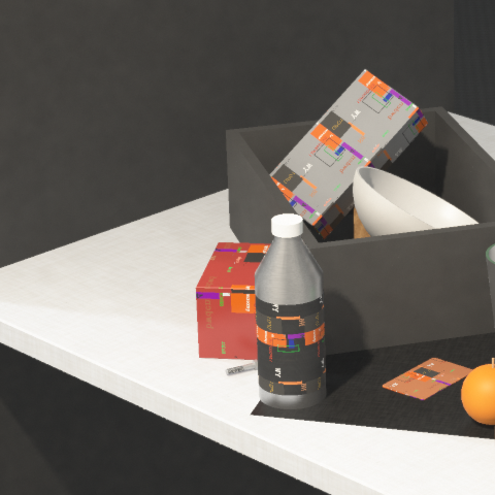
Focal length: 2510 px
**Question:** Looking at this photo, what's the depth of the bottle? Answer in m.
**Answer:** 2.43

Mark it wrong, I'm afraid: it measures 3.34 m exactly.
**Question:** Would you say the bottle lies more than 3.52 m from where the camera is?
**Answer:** no

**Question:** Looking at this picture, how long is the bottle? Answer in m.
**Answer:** 0.27

